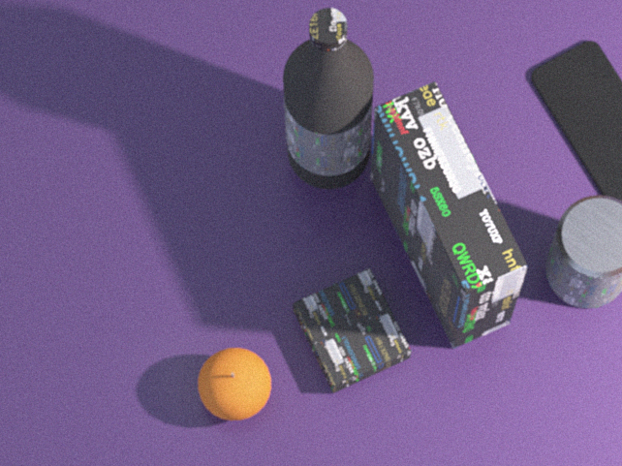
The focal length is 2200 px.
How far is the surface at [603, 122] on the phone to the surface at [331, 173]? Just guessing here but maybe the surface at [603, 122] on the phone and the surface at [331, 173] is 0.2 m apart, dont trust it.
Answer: About 0.26 m
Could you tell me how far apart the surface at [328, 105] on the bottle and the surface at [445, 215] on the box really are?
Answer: About 0.13 m
